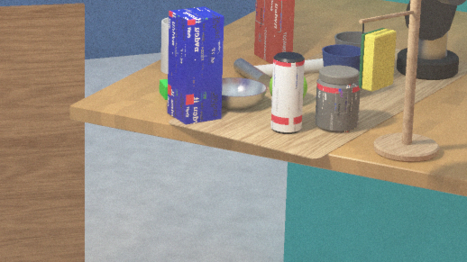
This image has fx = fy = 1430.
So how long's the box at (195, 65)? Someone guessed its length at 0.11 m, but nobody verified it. about 0.2 m
